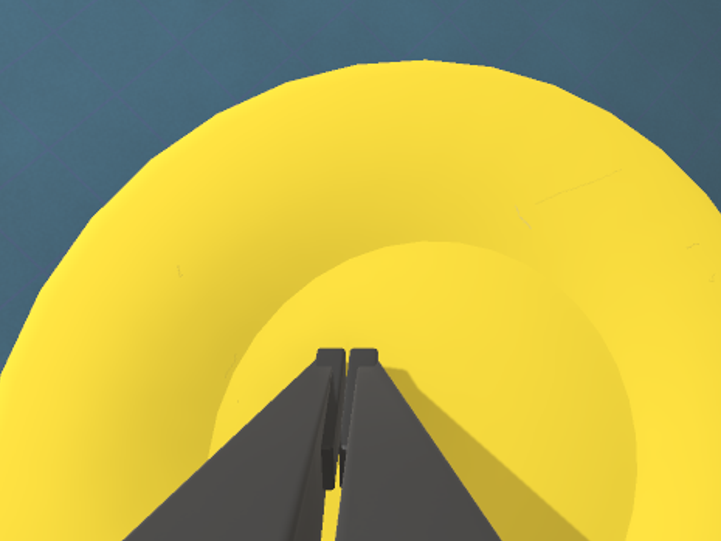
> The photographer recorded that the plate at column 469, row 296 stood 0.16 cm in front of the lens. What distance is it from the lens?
It looks closer to 0.162 m, so I'd double-check that 0.16 cm.
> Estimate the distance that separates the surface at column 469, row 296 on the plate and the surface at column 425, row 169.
Somewhere around 0.034 m.
